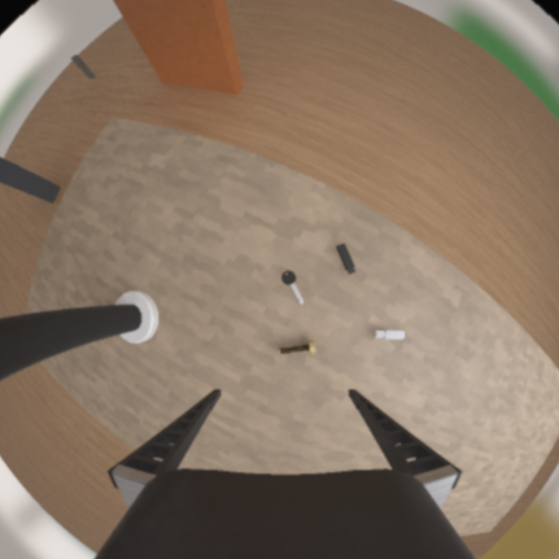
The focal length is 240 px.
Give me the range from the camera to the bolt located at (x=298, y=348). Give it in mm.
Around 347 mm.
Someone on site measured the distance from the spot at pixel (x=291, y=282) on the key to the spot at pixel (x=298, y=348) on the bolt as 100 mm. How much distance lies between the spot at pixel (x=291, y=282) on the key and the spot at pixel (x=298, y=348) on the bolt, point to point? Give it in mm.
100 mm.
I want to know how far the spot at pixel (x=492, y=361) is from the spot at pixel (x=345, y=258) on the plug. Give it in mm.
Around 394 mm.
